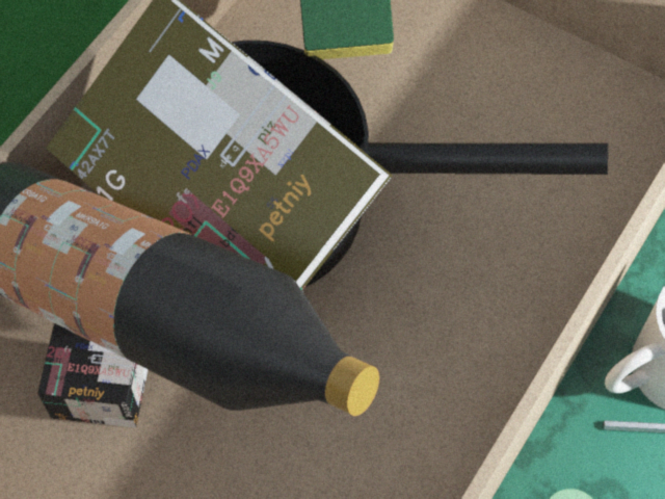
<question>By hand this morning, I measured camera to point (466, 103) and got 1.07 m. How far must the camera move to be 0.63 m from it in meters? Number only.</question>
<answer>0.44</answer>
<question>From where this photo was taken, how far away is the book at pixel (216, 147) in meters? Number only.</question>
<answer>0.87</answer>
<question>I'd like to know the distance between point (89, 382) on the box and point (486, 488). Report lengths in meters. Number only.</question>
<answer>0.28</answer>
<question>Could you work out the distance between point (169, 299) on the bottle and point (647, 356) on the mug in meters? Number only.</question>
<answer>0.33</answer>
